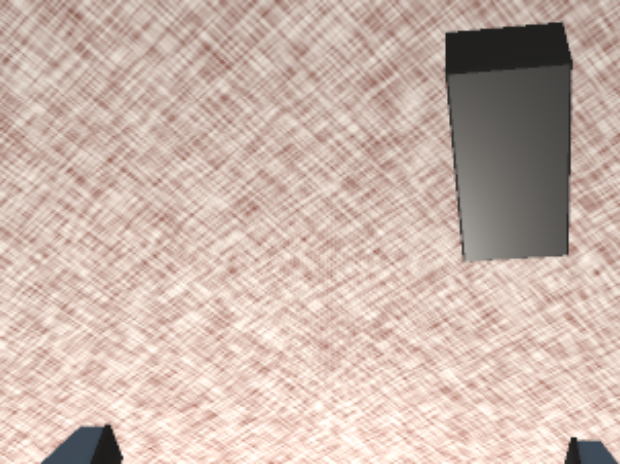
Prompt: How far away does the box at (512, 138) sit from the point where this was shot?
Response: 0.218 meters

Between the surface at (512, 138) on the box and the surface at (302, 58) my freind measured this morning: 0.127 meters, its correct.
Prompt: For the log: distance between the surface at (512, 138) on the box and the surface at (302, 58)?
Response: 0.127 meters

